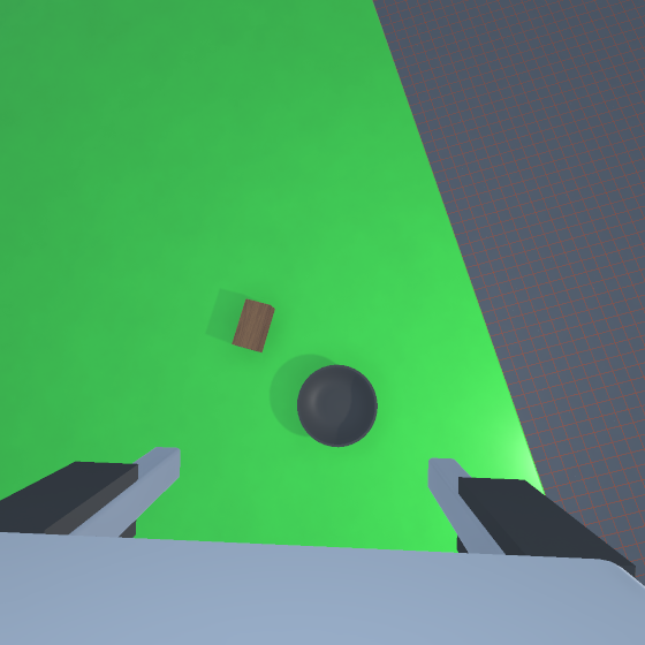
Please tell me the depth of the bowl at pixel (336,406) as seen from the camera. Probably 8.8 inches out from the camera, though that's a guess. The camera is 18.5 inches from the bowl at pixel (336,406).
